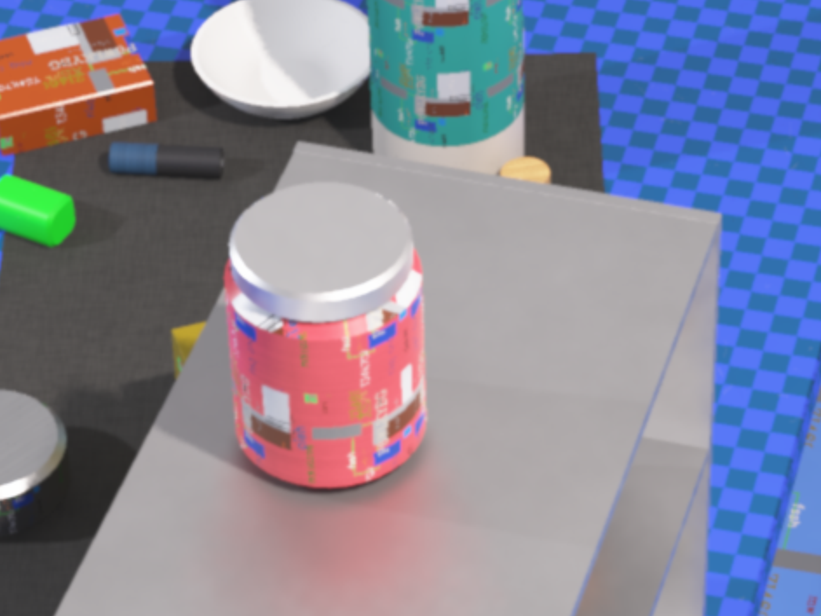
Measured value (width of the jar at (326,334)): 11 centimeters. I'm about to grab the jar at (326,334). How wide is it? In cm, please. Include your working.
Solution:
Real size ≈ 11.0 cm (from the question)
So the width is 11.0 cm.
